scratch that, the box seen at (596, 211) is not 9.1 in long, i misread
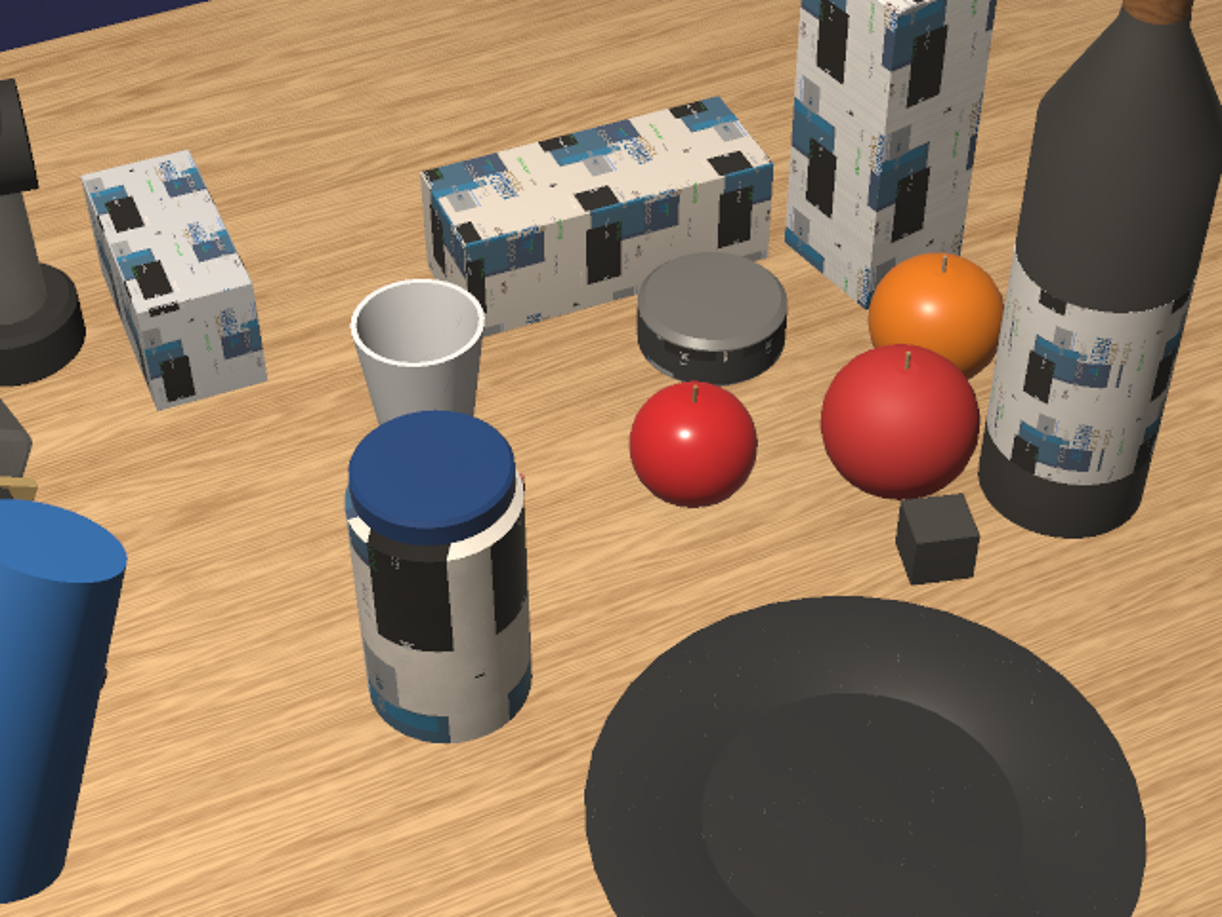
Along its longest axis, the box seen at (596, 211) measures 8.2 in.
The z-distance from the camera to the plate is 39.3 in.
